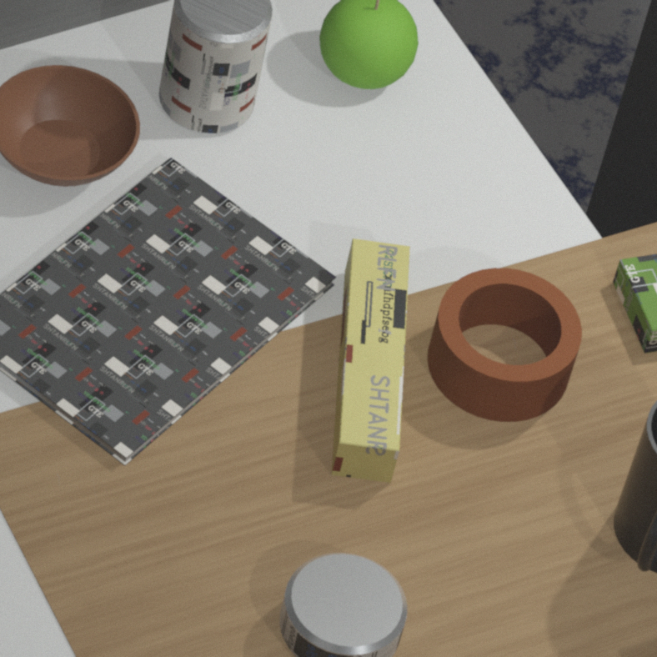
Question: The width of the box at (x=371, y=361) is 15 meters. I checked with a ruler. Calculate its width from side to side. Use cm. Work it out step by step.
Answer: 15 meters can't be right, so I'll go by the picture.
Depth ≈ 277.8 cm
Opposite edges: (339, 358), (403, 362)
Size in the image = √((403 − 339)² + (362 − 358)²) = 64 px
Focal length ≈ 3870 px
Physical size = depth × size in the image ÷ focal length = 277.8 × 64 ÷ 3870 = 4.6 cm
